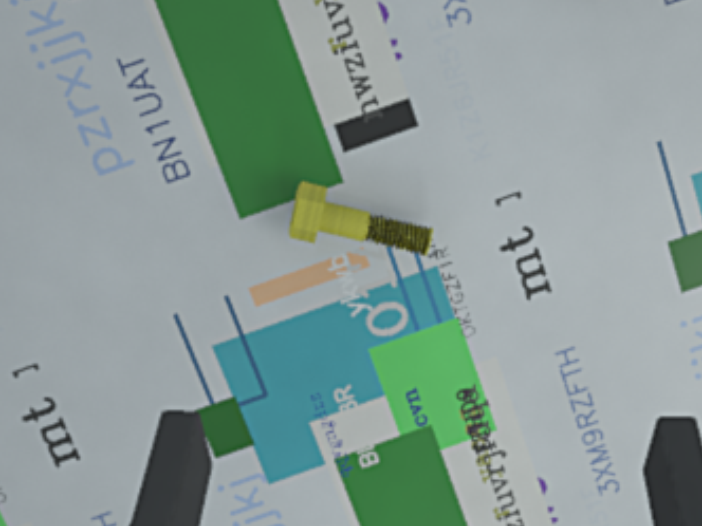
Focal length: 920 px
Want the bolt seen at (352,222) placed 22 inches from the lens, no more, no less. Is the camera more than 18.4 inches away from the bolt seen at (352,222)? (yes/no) no
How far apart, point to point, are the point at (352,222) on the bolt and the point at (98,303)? Measured point to point, the point at (352,222) on the bolt and the point at (98,303) are 4.1 inches apart.
